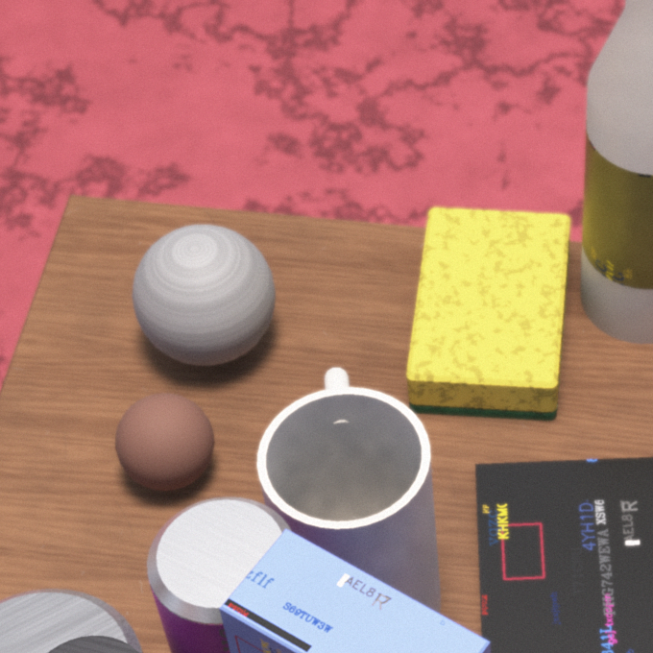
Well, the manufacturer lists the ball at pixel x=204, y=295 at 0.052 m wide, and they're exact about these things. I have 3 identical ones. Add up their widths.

0.156 m

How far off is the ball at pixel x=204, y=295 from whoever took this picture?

0.696 m

